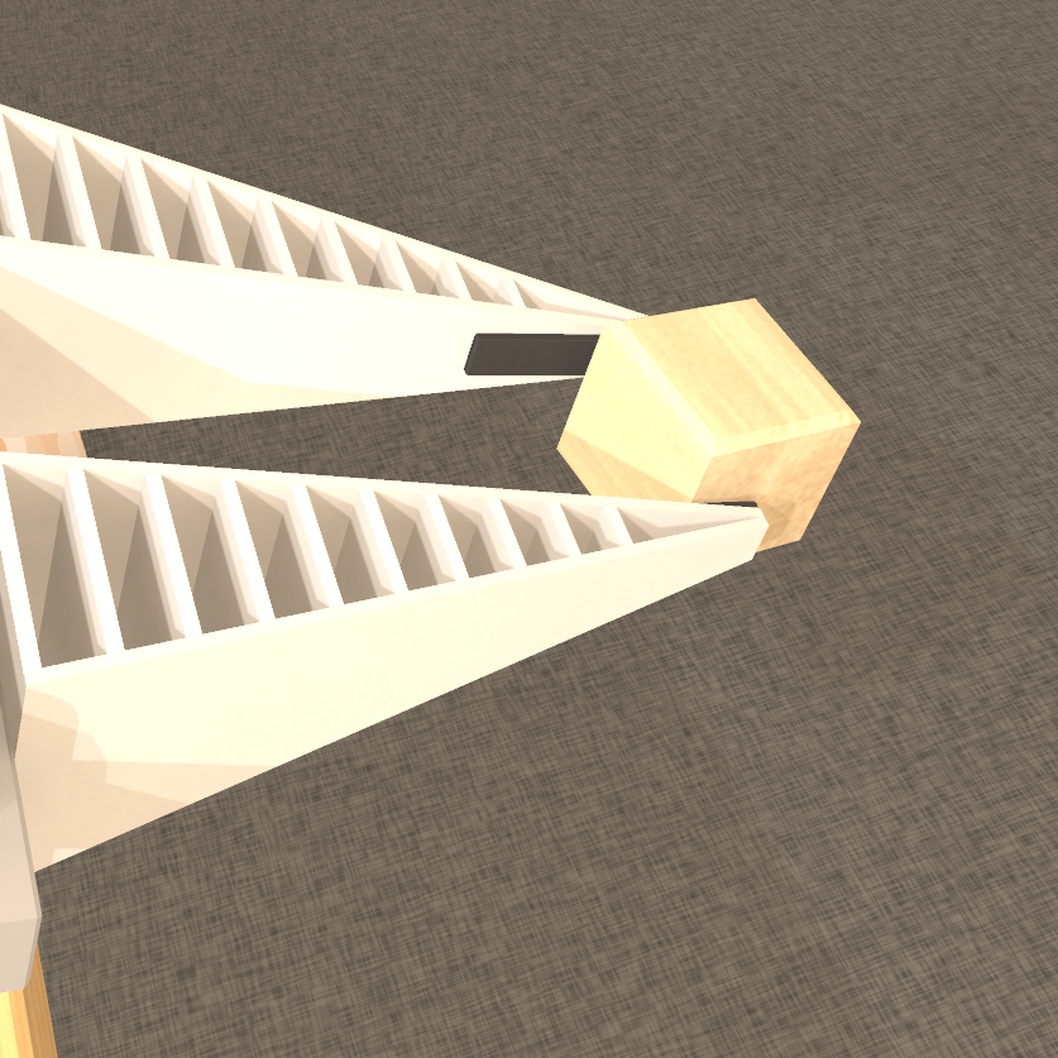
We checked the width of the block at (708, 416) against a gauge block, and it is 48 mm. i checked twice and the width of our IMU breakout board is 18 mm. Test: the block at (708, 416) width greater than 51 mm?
no
